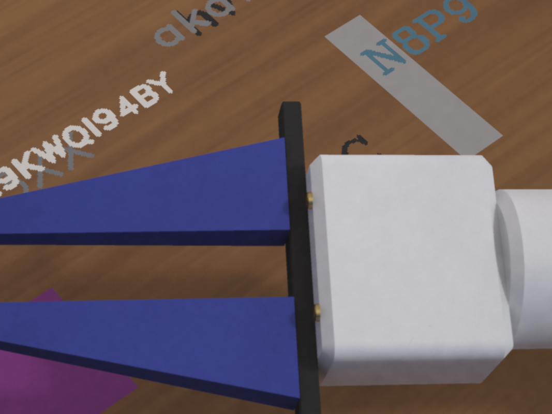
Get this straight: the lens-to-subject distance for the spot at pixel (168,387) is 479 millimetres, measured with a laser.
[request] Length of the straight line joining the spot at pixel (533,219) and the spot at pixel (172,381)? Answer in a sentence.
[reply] The direct distance between the spot at pixel (533,219) and the spot at pixel (172,381) works out to 112 millimetres.
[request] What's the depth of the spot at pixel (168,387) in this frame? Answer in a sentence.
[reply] The distance between the lens and the spot at pixel (168,387) is 479 millimetres.
